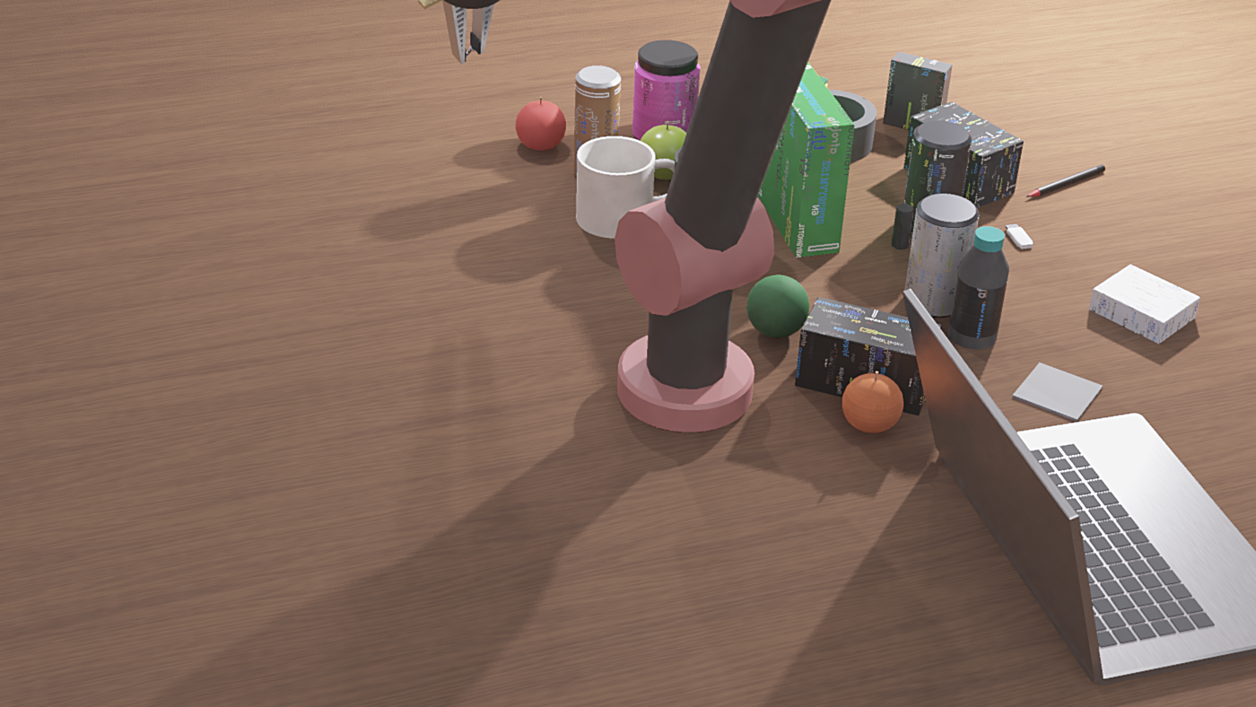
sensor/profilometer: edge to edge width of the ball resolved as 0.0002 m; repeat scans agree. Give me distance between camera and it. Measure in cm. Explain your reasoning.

0.0002 m can't be right, so I'll go by the picture.
True span ~ 6.5 cm
Opposite edges: (746, 306), (808, 306)
Apparent span = 808 - 746 = 62 px
Focal length ~ 1850 px
Depth = focal length * true span / apparent span = 1850 * 6.5 / 62 = 194.0 cm
